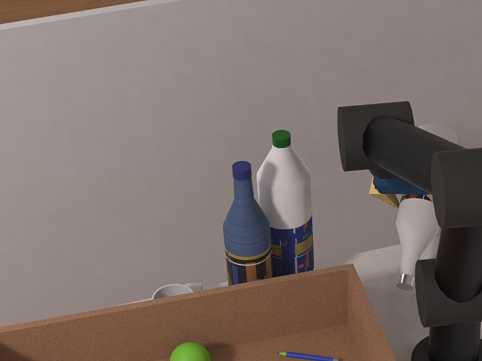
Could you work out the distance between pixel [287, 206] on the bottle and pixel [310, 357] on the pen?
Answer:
About 0.25 metres.
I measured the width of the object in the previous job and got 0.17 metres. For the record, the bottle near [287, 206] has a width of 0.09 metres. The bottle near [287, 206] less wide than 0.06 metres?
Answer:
No.
